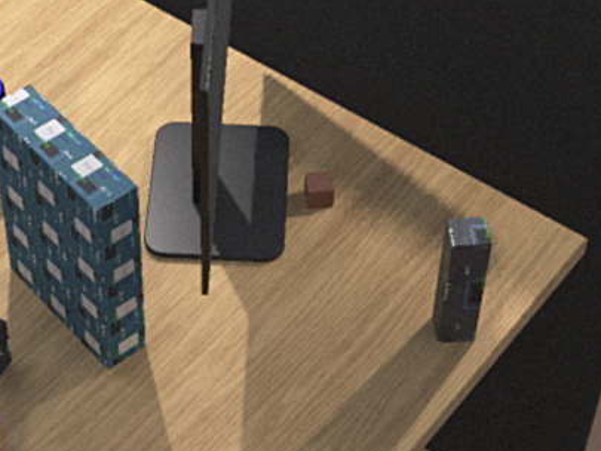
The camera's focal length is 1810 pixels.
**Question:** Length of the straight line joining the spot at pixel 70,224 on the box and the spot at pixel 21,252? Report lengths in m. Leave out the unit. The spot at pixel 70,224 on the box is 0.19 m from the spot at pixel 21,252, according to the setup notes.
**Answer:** 0.19

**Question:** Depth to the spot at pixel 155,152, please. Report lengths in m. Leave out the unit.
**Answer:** 2.28

